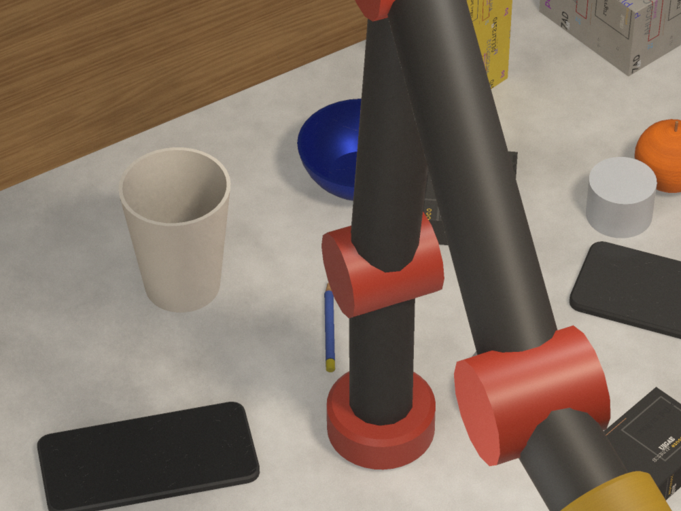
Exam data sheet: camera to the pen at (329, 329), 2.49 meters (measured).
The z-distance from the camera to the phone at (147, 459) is 2.37 meters.
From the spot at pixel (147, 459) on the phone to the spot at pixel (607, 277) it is 0.55 meters.
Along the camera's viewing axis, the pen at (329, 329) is 2.49 meters out.
